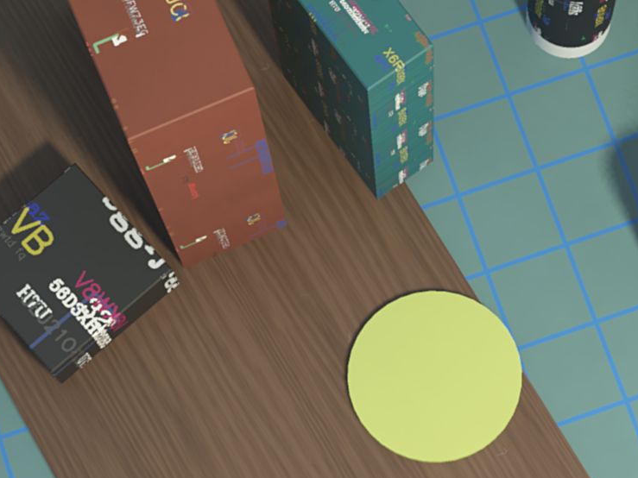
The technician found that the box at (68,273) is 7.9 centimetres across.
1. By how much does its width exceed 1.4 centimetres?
6.5 centimetres
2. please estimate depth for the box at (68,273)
about 103.1 centimetres
